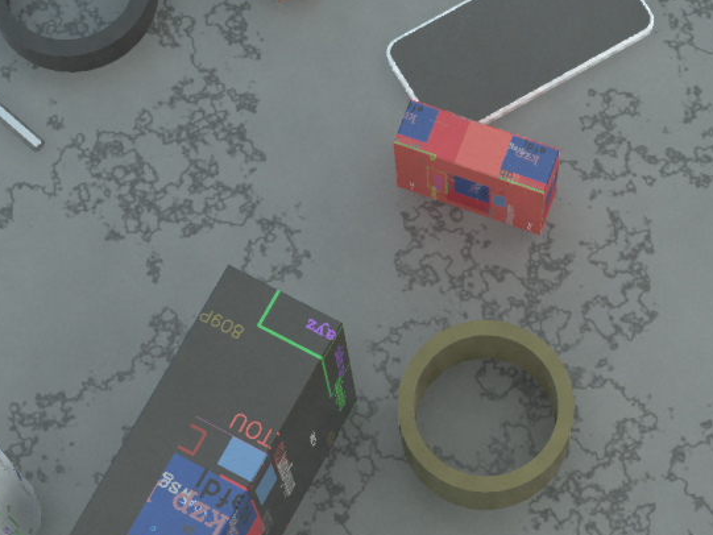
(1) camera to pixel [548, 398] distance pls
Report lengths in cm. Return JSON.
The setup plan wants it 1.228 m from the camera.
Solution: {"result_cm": 129.2}
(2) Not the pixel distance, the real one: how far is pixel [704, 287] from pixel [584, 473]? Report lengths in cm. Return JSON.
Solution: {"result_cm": 12.5}
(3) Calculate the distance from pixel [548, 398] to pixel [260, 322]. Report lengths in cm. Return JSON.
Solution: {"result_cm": 21.4}
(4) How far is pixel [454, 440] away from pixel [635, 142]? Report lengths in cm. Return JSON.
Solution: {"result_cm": 20}
